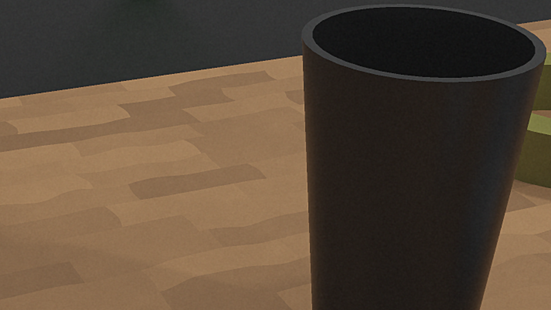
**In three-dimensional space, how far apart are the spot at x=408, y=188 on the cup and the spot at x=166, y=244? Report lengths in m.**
0.149 meters

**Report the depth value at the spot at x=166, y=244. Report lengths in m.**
0.429 meters

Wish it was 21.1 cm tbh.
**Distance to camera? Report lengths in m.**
0.429 meters

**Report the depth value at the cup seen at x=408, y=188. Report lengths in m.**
0.304 meters

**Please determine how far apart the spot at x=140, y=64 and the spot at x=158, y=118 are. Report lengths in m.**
2.224 meters

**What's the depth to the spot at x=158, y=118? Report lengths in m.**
0.543 meters

